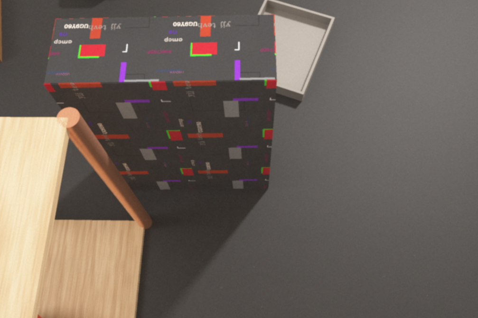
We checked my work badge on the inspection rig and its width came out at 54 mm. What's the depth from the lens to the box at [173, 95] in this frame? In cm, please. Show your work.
Real size ≈ 16.6 cm
Edges: (57, 103), (275, 101)
Size in pixels = sqrt((275 - 57)^2 + (103 - 101)^2) = 218 px
Focal length ≈ 480 px
Distance from the camera = focal length * real size / size in pixels = 480 * 16.6 / 218 = 36.6 cm
